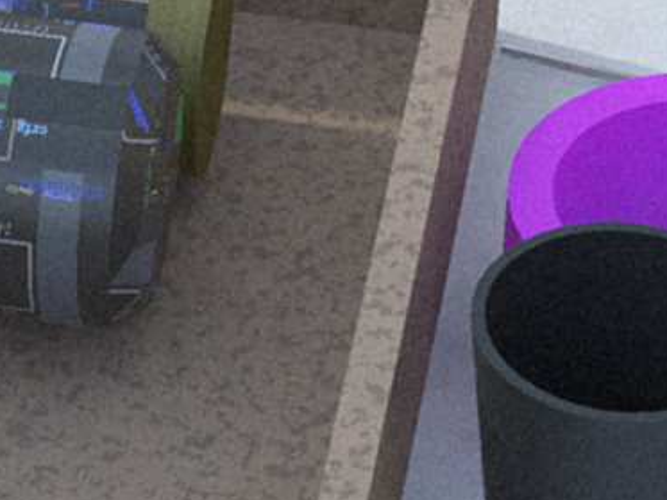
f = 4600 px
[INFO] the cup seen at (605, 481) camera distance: 99.1 centimetres
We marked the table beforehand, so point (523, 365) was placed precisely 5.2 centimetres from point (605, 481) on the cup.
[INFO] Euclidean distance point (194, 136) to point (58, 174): 7.5 centimetres
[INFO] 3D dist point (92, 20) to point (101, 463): 11.5 centimetres
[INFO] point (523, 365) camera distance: 102.5 centimetres
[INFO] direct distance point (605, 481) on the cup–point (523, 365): 5.2 centimetres
